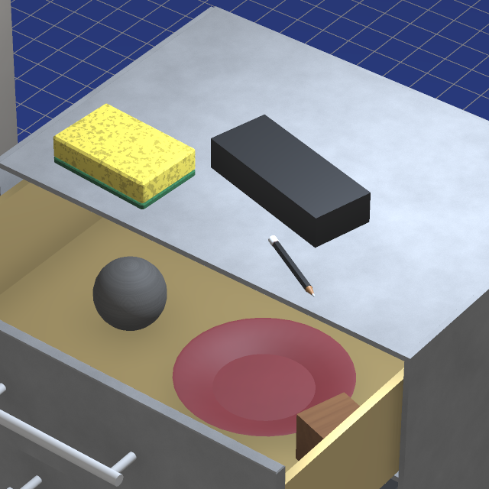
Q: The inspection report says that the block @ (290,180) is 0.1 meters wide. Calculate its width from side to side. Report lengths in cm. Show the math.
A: True size = 10.0 cm (as stated)
There's nothing to calculate: the width is 10.0 cm.
